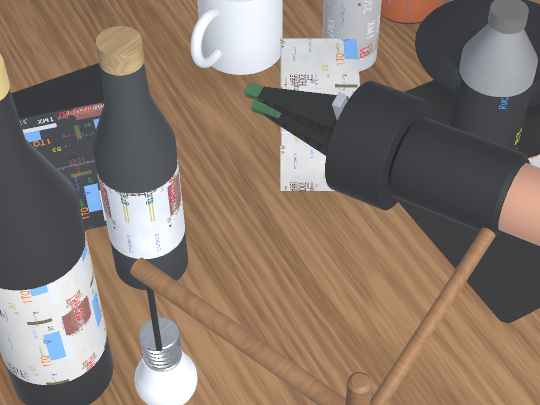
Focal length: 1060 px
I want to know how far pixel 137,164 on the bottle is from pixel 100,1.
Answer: approx 16 in
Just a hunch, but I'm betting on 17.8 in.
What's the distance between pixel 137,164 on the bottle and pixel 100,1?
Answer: Straight line: 16 in.
